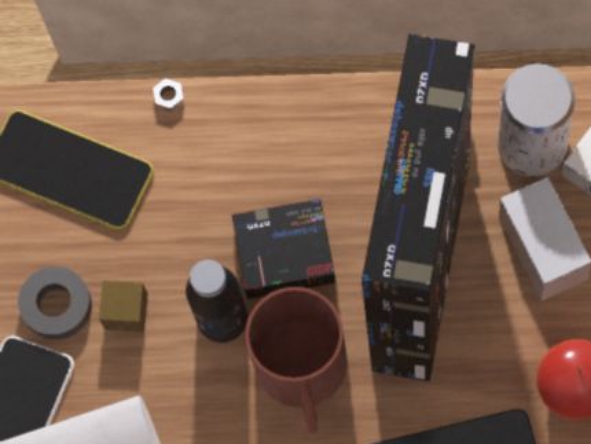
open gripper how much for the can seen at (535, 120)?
approx. 6 centimeters
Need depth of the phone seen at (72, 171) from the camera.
approx. 198 centimeters
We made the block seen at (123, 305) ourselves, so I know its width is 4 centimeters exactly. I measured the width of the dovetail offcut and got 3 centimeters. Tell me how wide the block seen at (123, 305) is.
4 centimeters
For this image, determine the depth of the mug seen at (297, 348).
approx. 184 centimeters
